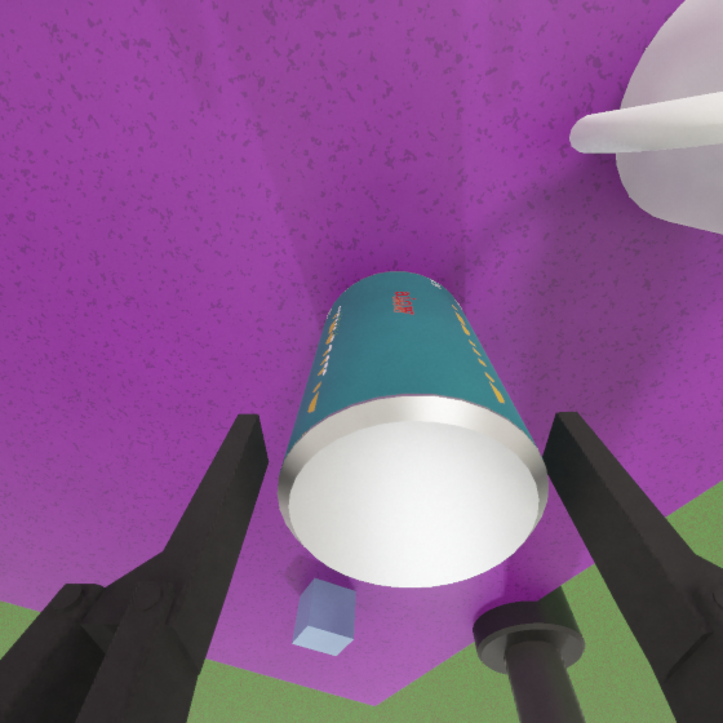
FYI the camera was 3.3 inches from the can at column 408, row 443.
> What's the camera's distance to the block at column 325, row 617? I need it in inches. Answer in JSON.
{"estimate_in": 10.9}
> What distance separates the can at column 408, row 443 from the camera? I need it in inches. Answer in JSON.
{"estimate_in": 3.3}
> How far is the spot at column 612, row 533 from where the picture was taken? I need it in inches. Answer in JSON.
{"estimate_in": 3.4}
